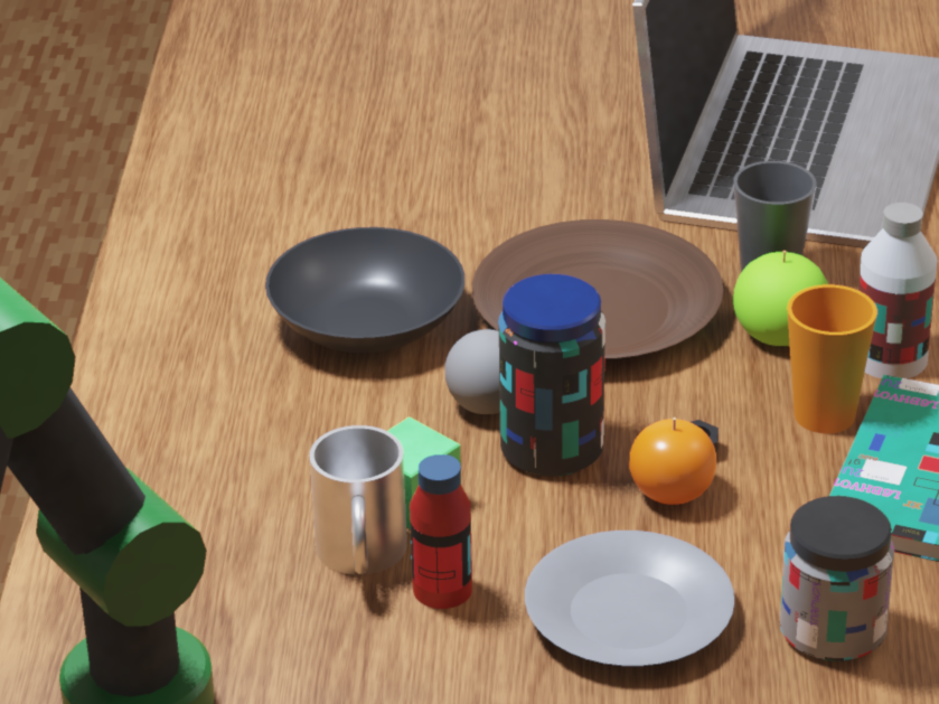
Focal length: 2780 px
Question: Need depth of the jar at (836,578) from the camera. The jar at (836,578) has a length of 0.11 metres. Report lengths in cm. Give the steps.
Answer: Physical size = 11.0 cm (as stated)
Endpoints: (830, 659), (843, 496)
Size in the image = sqrt((843 - 830)^2 + (659 - 496)^2) = 164 px
Distance from the camera = focal length * physical size / size in the image = 2780 * 11.0 / 164 = 186.5 cm
